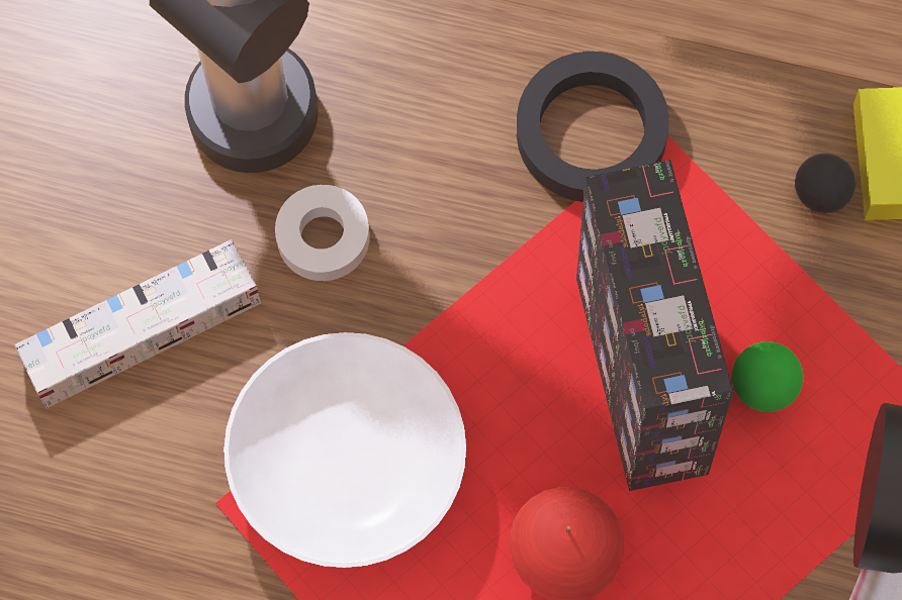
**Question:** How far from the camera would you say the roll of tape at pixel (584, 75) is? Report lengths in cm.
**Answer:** Roughly 186cm.

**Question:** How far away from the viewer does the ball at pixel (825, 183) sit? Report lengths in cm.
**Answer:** Roughly 179cm.

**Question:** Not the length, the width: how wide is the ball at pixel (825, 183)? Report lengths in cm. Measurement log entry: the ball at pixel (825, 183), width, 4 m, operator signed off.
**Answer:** That 4 m doesn't fit this picture. I'd estimate 4cm.

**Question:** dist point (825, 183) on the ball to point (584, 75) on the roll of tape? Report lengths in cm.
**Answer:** Roughly 19cm.

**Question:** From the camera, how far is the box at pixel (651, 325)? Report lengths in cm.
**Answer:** Roughly 159cm.

